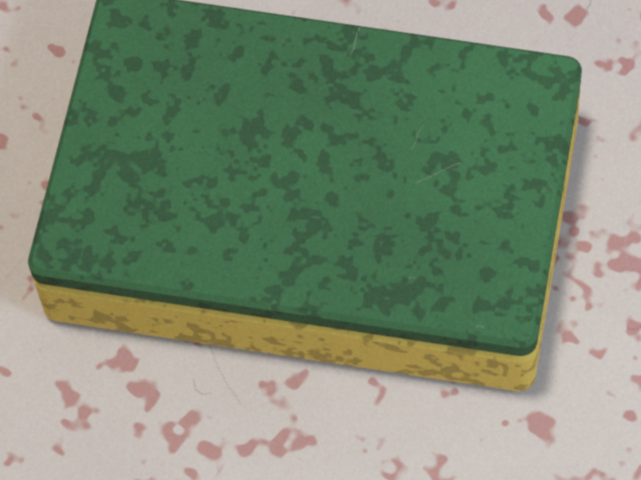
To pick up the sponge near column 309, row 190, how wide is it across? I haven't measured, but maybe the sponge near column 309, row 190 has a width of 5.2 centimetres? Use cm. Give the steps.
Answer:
Depth ~ 53.2 cm
Edges: (278, 354), (328, 22)
Size in pixels = sqrt((328 - 278)**2 + (354 - 22)**2) = 336 px
Focal length ~ 2720 px
Real size = depth * size in pixels / focal length = 53.2 * 336 / 2720 = 6.6 cm
